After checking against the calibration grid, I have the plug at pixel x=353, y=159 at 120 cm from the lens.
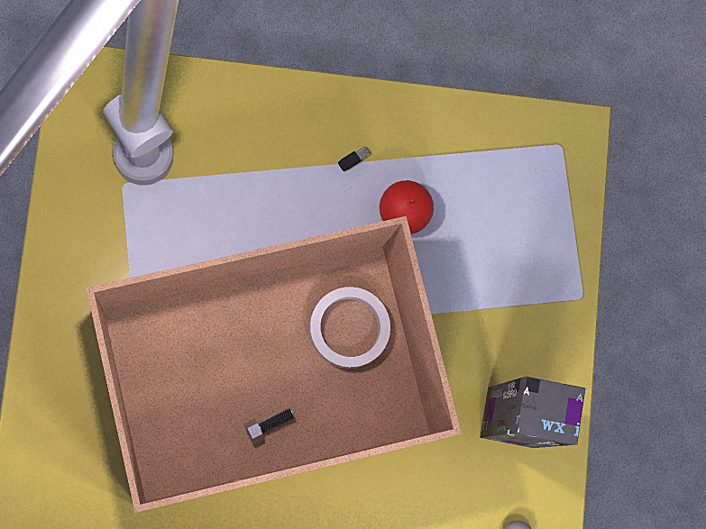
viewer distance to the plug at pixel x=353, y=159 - 120 cm.
